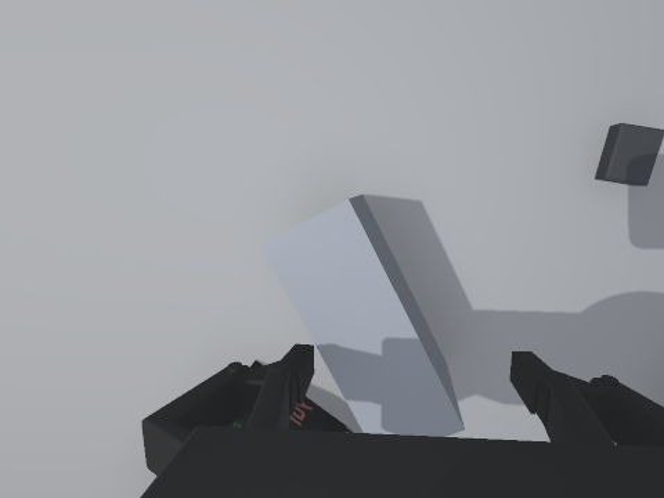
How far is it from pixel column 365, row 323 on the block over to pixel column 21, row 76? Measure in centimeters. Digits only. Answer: 22.5
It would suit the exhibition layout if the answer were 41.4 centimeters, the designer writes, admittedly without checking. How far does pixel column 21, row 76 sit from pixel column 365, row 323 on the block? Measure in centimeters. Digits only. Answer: 22.5
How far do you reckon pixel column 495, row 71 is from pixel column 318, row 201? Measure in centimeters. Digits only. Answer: 10.7
